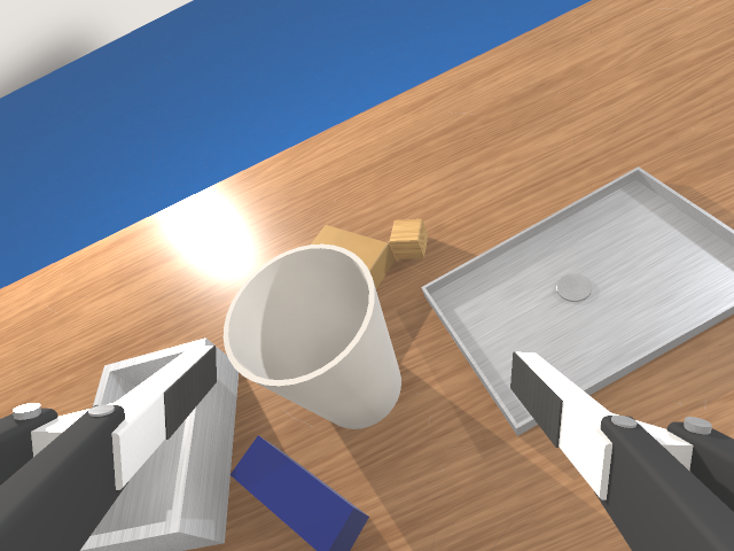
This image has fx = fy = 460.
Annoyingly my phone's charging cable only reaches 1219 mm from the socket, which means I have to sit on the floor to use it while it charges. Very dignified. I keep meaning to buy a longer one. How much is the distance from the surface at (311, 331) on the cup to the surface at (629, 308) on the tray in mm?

204

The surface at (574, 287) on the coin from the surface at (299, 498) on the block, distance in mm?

217

